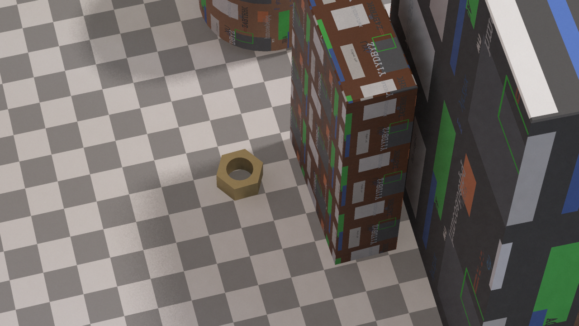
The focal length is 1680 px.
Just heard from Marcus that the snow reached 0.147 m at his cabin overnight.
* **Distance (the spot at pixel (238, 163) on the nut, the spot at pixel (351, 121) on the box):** 0.171 m.
